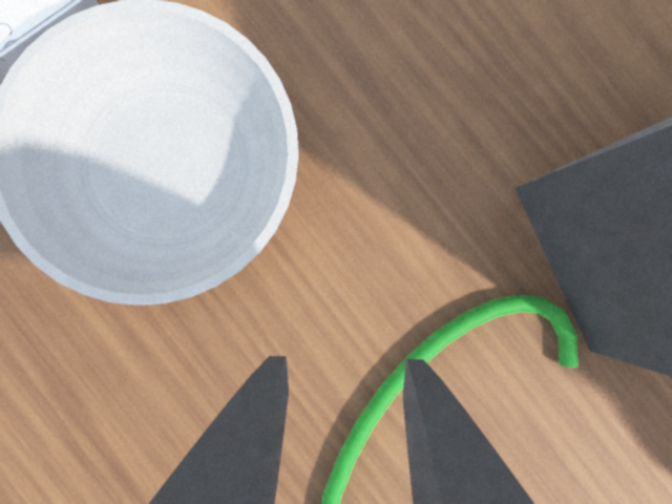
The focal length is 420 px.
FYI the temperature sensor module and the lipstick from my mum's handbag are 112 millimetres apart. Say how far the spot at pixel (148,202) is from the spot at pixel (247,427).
~97 millimetres

